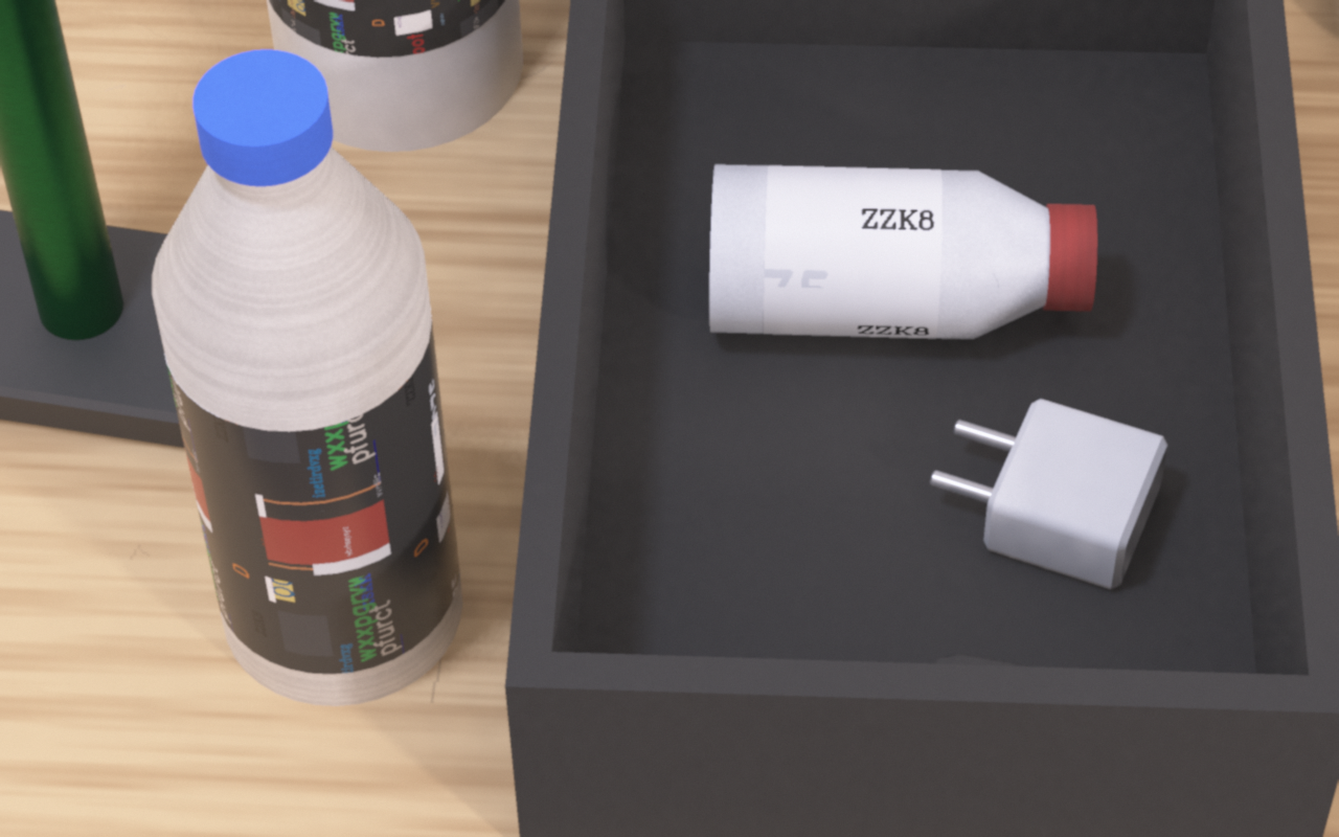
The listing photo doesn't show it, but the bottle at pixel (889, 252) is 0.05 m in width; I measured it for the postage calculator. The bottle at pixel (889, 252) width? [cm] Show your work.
Physical size ≈ 5.0 cm (as stated)
Answer: 5.0 cm
